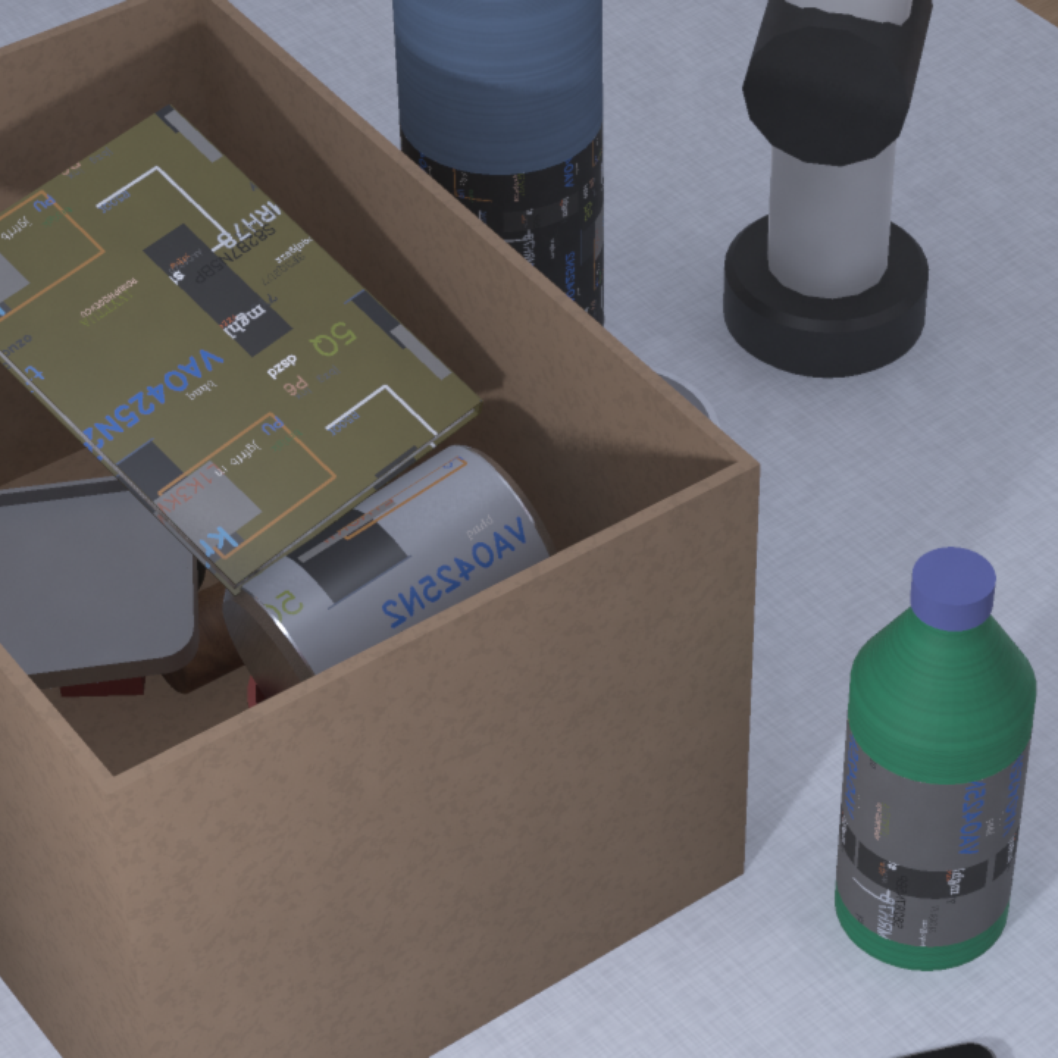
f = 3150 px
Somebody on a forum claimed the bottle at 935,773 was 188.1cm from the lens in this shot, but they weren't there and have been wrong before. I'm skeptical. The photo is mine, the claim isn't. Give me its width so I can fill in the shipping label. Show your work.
Distance ≈ 116.4 cm
Edge pixels: (845, 747), (1026, 770)
Span in pixels = √((1026 − 845)² + (770 − 747)²) = 182 px
Real span = distance × span in pixels ÷ focal length = 116.4 × 182 ÷ 3150 = 6.7 cm
